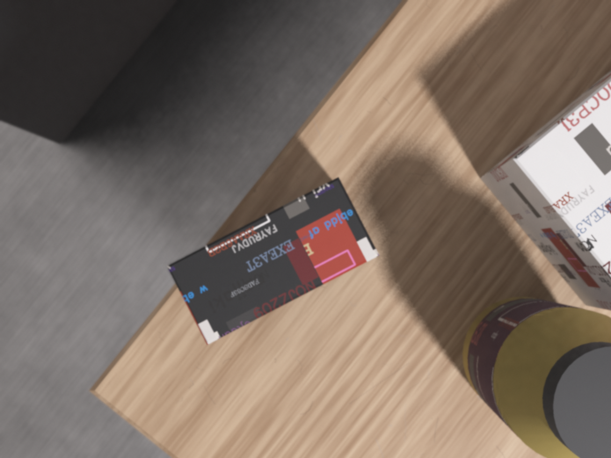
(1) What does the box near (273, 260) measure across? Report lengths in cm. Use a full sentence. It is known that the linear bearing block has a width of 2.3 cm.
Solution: The physical width of the box near (273, 260) comes out to 2.8 cm.
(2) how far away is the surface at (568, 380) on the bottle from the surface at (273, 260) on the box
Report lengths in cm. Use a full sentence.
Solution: A straight line from the surface at (273, 260) on the box to the surface at (568, 380) on the bottle would be 10.6 cm long.
